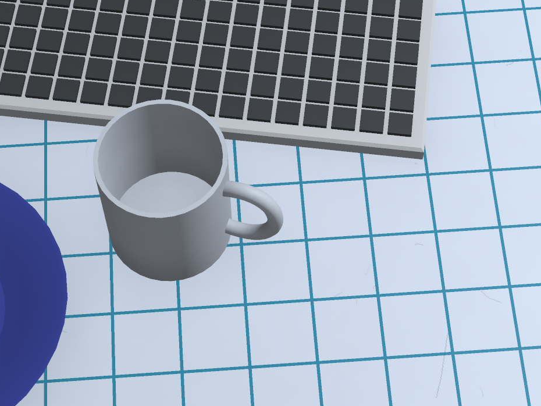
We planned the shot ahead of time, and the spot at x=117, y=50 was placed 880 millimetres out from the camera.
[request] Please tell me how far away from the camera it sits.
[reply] 880 millimetres
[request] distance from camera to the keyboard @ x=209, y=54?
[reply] 875 millimetres
